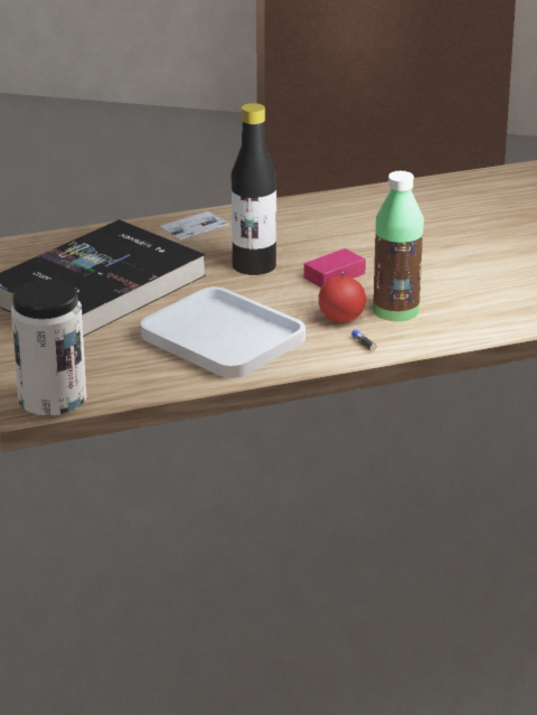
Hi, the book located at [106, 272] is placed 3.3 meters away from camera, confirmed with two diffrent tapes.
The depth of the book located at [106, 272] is 3.3 meters.
